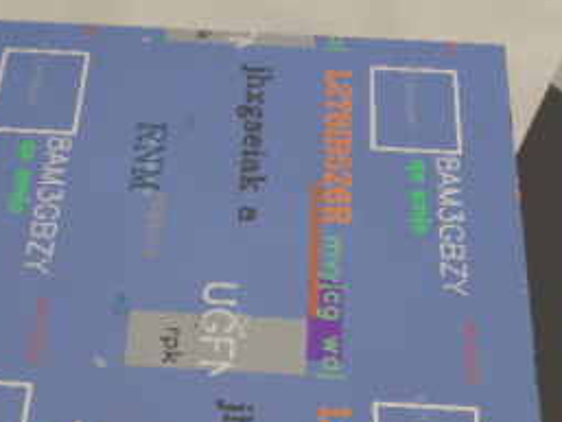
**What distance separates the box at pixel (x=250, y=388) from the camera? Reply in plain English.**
The box at pixel (x=250, y=388) sits 27.1 cm from the camera.

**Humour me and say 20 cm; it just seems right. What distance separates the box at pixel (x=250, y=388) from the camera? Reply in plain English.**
The box at pixel (x=250, y=388) has a depth from the camera of 27.1 cm.

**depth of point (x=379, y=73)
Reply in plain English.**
Measured from the camera, point (x=379, y=73) is 33 cm away.

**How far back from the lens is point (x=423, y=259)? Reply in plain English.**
The camera sees point (x=423, y=259) at a depth of 29.4 cm.

